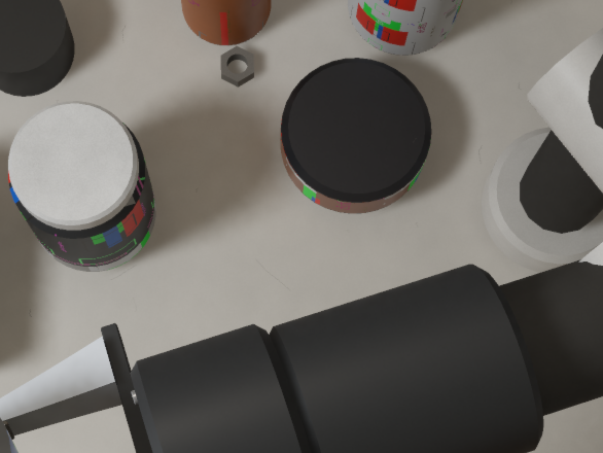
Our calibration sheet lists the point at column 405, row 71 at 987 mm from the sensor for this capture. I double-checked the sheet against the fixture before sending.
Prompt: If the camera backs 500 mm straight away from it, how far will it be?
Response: 1487 mm

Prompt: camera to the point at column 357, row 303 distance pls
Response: 557 mm

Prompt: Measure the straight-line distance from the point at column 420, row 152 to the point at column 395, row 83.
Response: 46 mm

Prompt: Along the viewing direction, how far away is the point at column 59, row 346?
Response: 941 mm

